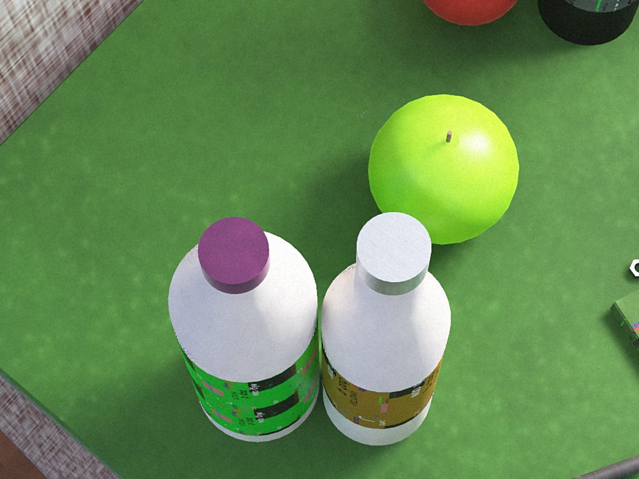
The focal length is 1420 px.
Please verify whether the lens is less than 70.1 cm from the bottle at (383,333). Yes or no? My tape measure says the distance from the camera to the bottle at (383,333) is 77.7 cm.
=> No.
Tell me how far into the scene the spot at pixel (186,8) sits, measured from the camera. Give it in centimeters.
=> It's 109.4 cm away.
